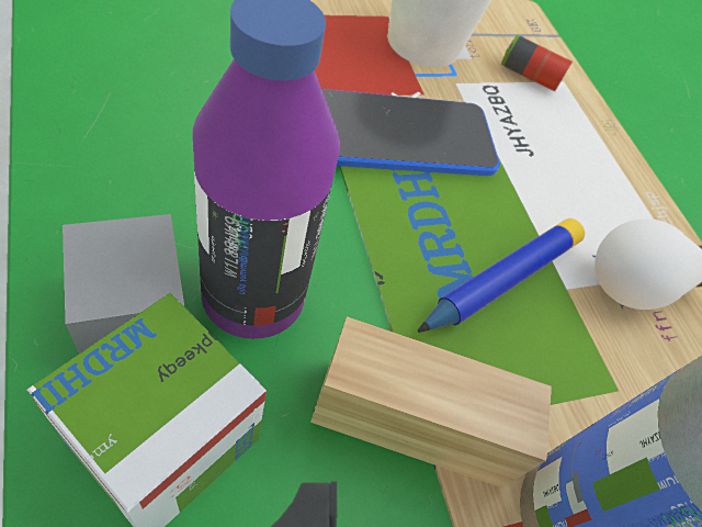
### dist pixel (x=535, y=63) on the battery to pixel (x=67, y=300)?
Estimated: 383 mm.

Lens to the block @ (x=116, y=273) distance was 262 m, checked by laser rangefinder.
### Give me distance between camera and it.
About 262 mm, going by the photo. Is 262 m a typo?

